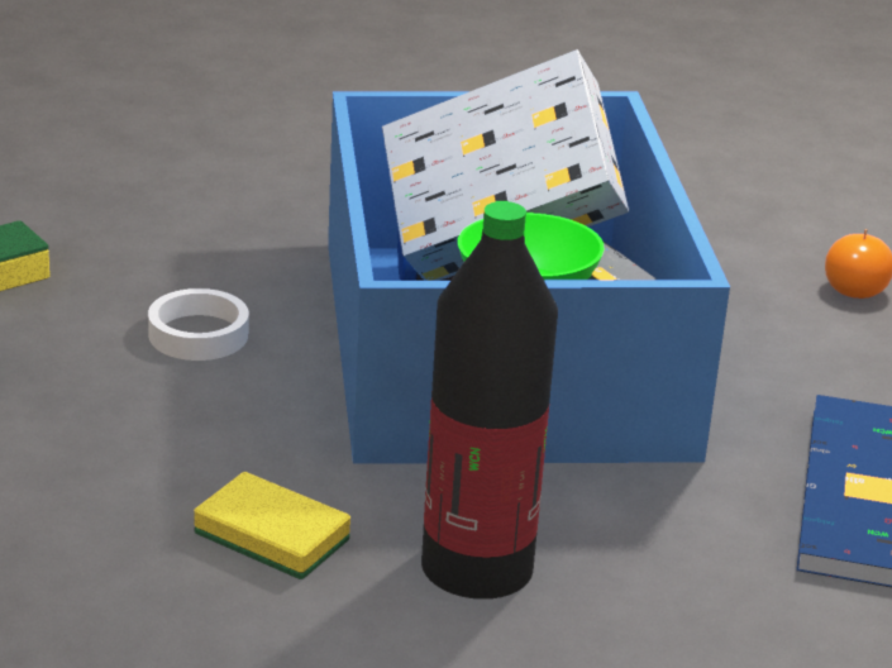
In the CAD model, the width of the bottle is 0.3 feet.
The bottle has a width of 0.3 feet.
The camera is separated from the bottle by 5.1 feet.
